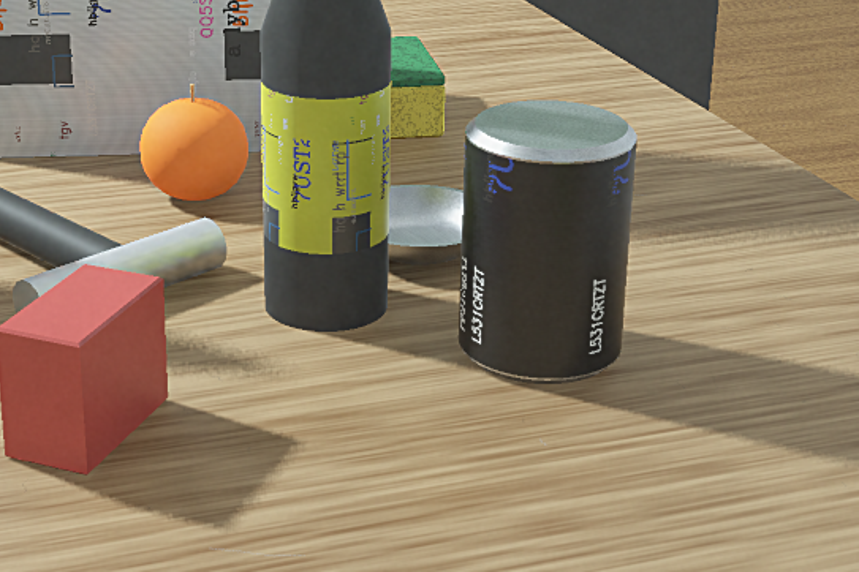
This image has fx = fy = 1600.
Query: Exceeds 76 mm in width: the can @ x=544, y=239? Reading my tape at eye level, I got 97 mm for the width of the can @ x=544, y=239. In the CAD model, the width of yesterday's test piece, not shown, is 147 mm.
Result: yes
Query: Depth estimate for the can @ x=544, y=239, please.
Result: 913 mm
